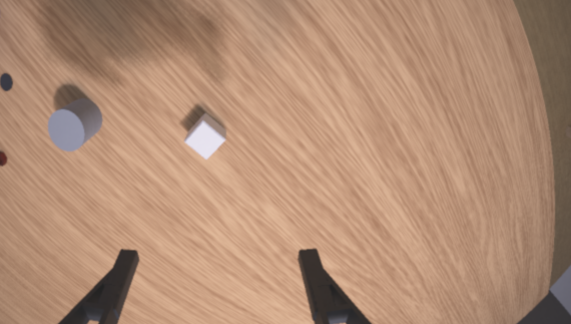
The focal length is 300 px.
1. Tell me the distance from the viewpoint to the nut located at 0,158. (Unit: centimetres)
About 24.9 cm.
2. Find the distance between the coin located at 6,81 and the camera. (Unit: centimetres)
About 21.4 cm.
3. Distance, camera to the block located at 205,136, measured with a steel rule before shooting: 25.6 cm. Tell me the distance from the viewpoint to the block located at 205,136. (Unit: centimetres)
25.6 cm.
